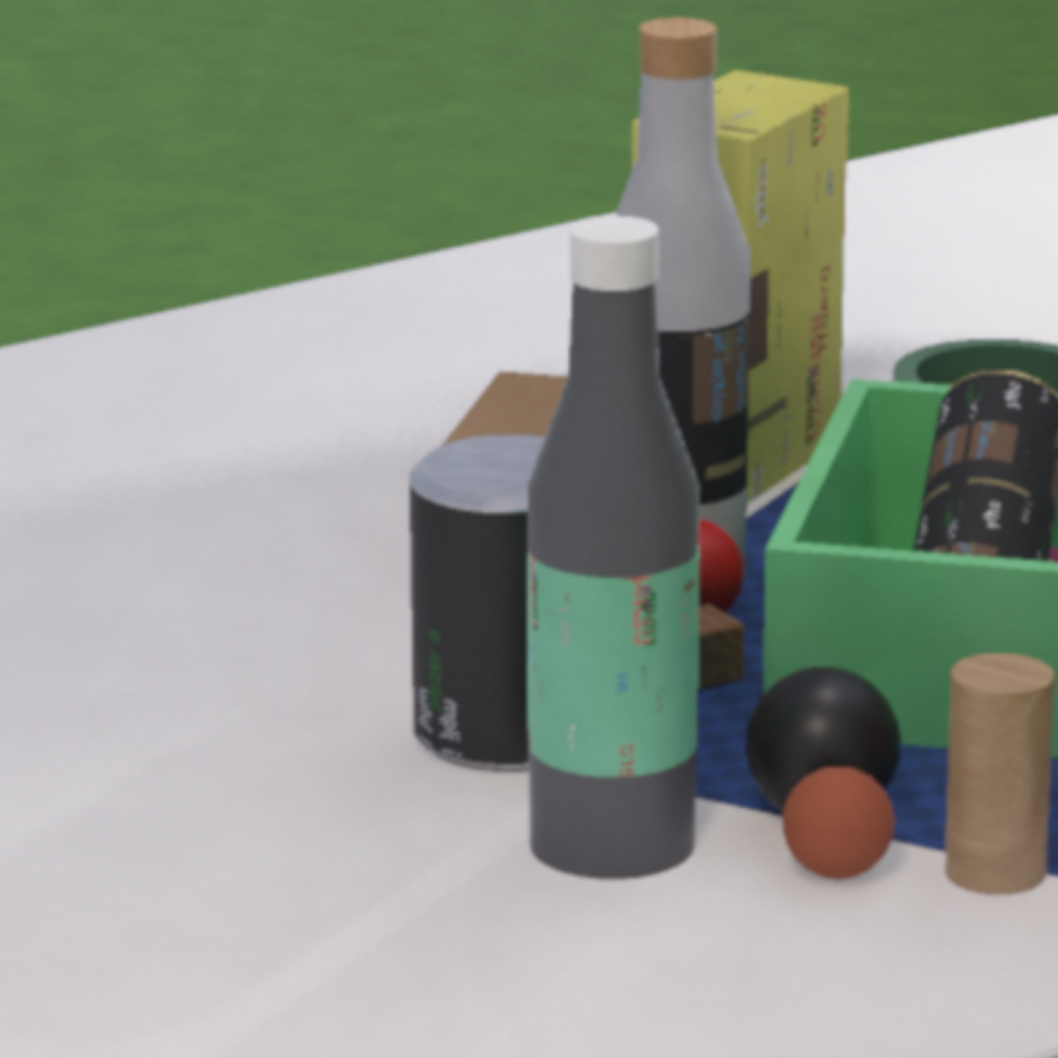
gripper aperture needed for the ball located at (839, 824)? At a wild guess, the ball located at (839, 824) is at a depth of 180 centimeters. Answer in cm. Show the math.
Distance from the camera ≈ 159.9 cm
Endpoints: (784, 823), (892, 823)
Size in the image = 892 - 784 = 108 px
Focal length ≈ 4550 px
Real size = distance from the camera · size in the image / focal length = 159.9 · 108 / 4550 = 3.8 cm
